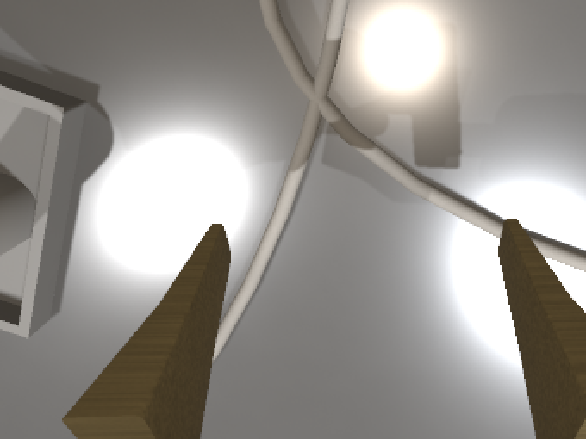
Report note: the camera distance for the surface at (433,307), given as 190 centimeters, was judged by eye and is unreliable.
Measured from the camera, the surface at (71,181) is 21.5 centimeters away.
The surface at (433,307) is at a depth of 20.5 centimeters.
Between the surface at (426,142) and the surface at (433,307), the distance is 6.8 centimeters.
